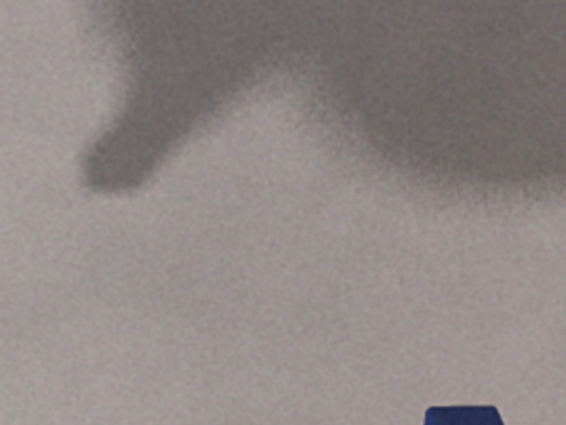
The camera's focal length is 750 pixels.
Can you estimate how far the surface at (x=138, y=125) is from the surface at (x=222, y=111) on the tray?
1.4 centimeters
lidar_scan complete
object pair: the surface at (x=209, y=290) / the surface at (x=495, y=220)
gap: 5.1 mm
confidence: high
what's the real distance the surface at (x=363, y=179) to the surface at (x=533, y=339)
4.9 centimeters
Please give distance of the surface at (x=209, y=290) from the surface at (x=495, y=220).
That 5.1 mm doesn't fit this picture. I'd estimate 5.1 centimeters.
